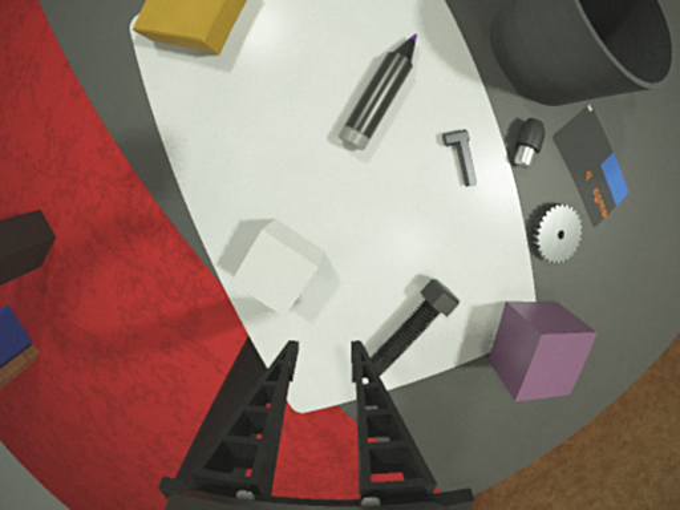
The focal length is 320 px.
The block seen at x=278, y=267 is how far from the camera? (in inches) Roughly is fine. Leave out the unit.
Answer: 7
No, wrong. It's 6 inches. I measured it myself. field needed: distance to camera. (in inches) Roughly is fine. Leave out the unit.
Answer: 6
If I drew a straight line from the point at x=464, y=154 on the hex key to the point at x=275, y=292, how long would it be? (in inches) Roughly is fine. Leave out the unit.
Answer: 5
